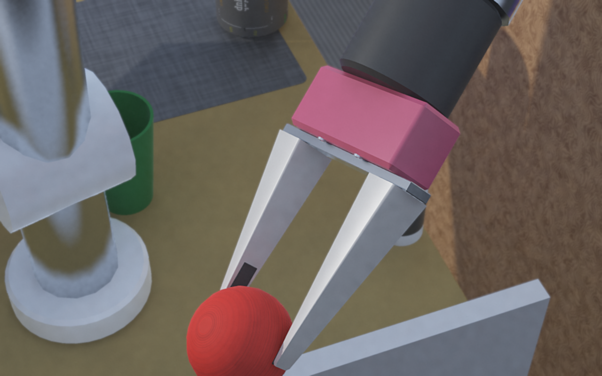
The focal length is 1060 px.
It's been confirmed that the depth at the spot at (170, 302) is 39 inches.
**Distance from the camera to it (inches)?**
39 inches

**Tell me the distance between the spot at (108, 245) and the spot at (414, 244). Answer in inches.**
approximately 11.7 inches

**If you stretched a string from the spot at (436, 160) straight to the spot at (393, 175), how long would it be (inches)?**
approximately 1.1 inches

